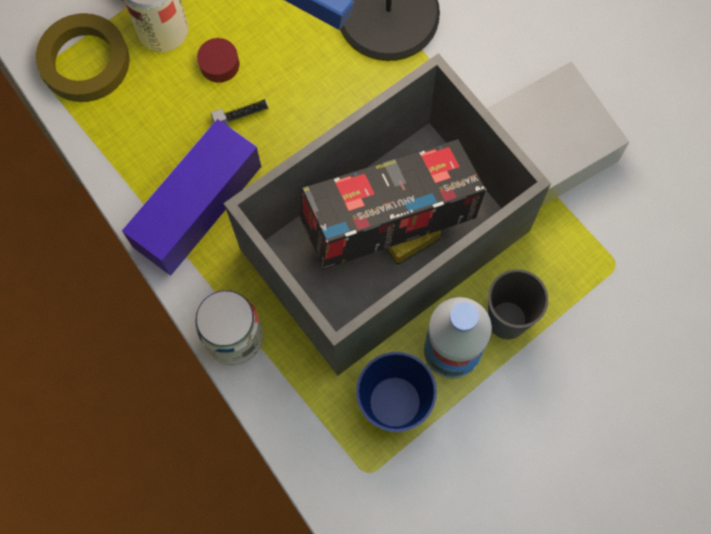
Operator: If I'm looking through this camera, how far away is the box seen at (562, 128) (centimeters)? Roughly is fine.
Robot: about 140cm
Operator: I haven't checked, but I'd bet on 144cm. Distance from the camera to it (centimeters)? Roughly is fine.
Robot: about 140cm
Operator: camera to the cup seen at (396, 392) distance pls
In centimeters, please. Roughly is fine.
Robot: about 137cm
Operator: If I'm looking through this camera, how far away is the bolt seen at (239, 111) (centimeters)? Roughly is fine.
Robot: about 146cm
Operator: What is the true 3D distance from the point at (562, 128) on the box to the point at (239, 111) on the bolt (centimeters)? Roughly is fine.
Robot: about 40cm
